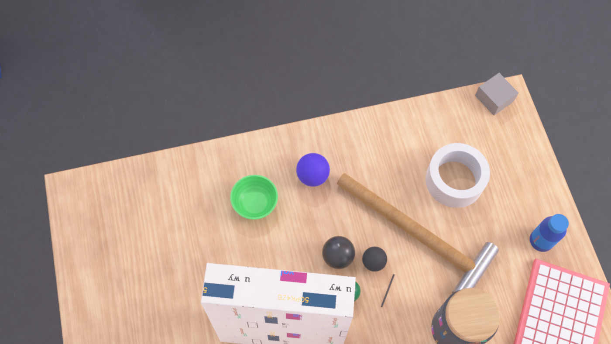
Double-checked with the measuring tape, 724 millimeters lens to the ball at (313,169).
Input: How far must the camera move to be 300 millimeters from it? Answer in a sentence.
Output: That would be 424 millimeters.
